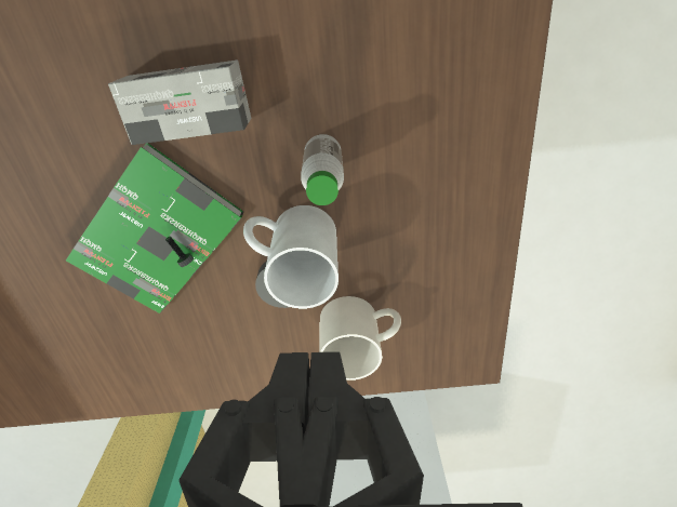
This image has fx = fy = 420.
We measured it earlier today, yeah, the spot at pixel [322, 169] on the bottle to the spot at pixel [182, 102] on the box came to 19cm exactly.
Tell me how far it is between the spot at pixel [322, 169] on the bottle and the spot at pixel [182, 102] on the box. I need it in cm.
19cm
